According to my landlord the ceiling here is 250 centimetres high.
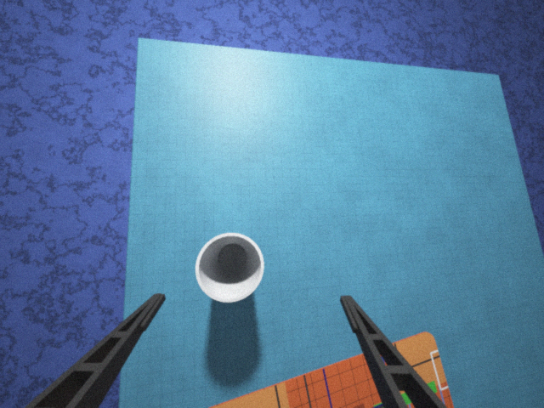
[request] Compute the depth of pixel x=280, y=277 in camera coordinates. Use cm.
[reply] 30.3
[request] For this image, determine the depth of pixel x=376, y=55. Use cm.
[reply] 122.1
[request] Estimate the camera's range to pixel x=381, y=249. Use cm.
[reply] 33.7
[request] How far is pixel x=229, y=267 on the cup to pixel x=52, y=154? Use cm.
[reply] 105.7
